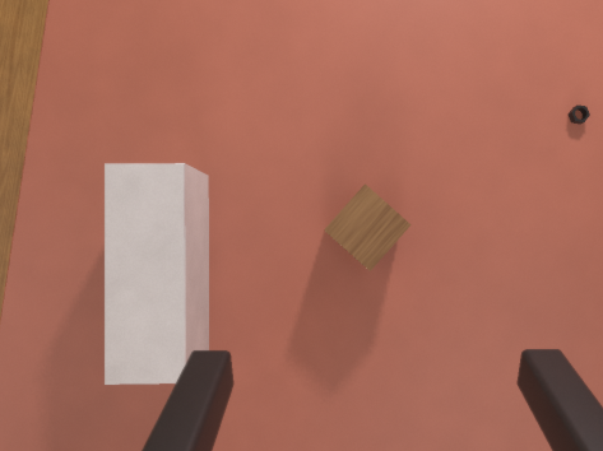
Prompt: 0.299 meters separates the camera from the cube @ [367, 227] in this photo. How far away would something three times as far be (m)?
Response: That comes to 0.897 meters.

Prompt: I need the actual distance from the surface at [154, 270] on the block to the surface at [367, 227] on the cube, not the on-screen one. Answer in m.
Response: It comes to 0.132 meters.

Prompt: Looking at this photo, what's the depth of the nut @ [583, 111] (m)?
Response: It's 0.329 meters away.

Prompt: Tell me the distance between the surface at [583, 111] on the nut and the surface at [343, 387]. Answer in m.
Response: 0.265 meters

